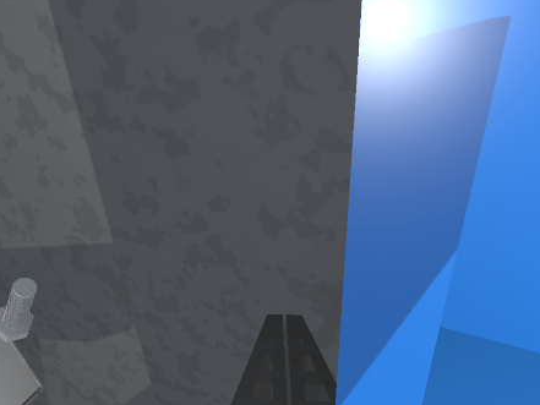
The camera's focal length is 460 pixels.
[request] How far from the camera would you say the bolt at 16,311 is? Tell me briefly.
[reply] Maybe 19.6 cm.
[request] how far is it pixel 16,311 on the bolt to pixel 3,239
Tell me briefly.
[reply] My estimate is 3.2 cm.
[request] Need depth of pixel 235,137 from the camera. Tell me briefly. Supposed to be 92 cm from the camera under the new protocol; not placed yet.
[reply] About 12 cm from the camera.
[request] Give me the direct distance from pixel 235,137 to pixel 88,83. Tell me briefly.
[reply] Roughly 4.8 cm.
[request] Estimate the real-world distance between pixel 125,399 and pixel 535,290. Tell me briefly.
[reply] I get 19.1 cm.
